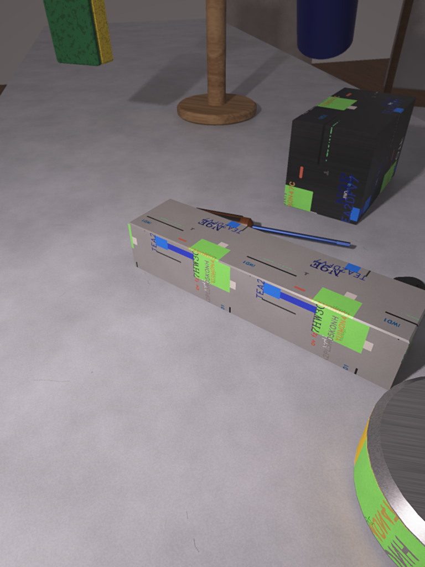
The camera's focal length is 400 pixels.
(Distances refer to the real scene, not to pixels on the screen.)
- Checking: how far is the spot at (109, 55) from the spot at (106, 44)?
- ~11 millimeters.
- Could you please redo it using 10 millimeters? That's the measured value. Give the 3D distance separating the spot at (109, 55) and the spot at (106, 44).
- 10 millimeters.
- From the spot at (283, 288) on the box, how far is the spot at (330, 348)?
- ~40 millimeters.
